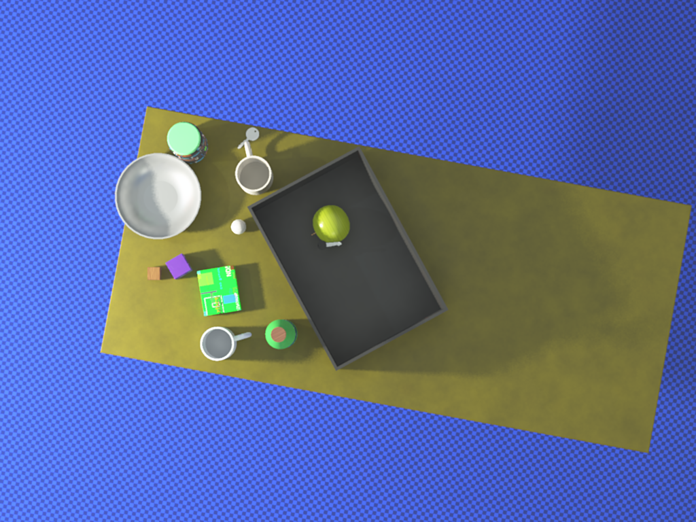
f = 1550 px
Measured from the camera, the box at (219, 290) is 3.24 metres away.
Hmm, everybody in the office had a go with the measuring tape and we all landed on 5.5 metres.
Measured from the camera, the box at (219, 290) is 5.5 metres away.
